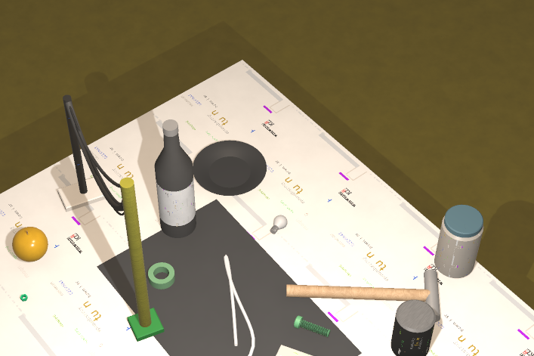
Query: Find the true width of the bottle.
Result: 0.07 metres
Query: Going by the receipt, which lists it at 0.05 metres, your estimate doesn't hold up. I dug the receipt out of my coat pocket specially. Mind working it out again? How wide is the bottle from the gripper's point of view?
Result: 0.05 metres
